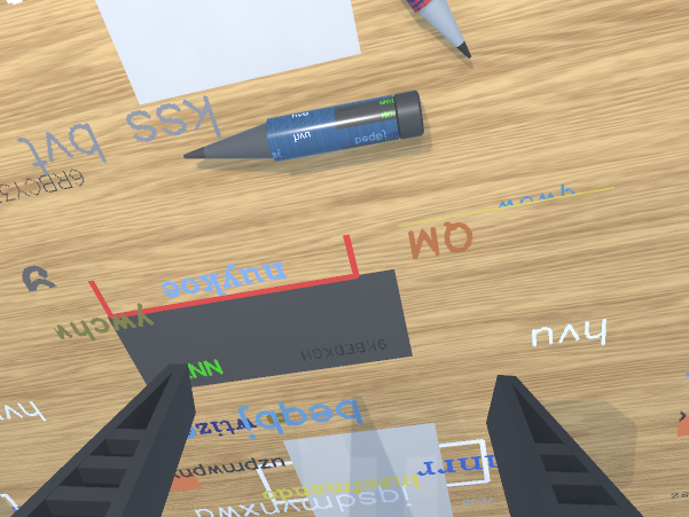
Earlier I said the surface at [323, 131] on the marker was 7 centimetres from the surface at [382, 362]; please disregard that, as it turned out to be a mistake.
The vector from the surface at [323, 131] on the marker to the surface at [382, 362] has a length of 14.3 centimetres.
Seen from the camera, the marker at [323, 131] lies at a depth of 20.3 centimetres.
